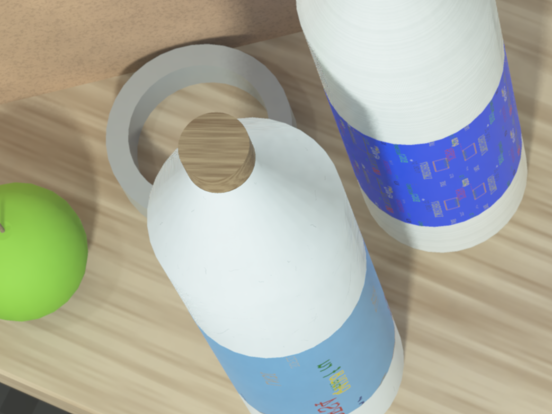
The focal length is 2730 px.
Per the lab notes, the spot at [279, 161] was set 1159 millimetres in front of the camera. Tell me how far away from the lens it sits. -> 1159 millimetres
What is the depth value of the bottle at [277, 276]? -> ~1174 millimetres
